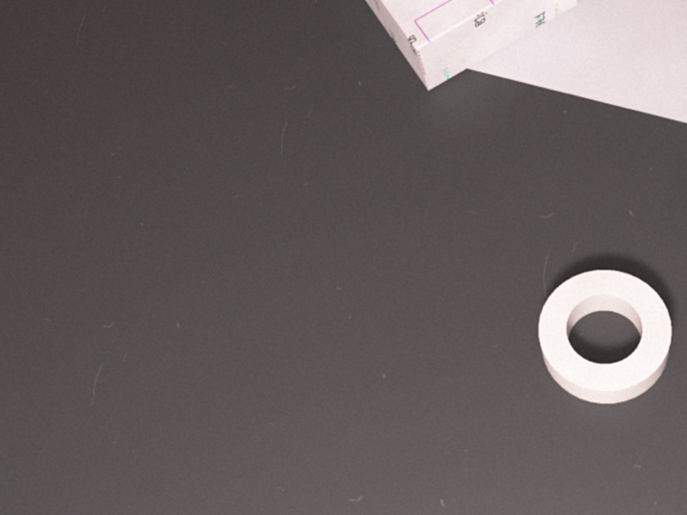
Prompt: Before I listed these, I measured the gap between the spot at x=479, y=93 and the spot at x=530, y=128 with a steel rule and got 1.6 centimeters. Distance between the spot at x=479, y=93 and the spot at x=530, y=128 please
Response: 1.6 centimeters

